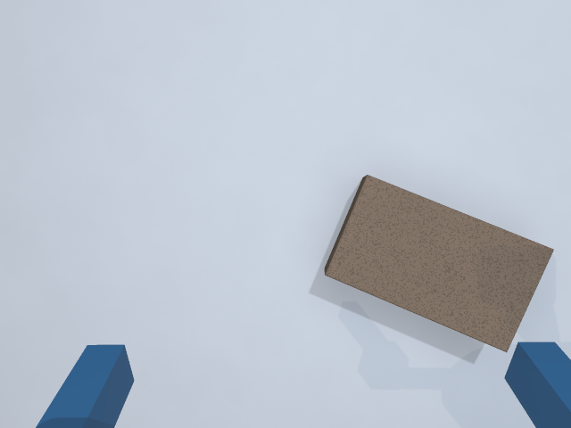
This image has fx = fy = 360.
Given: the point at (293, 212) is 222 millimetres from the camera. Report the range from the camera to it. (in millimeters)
222

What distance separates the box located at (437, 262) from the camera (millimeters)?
194

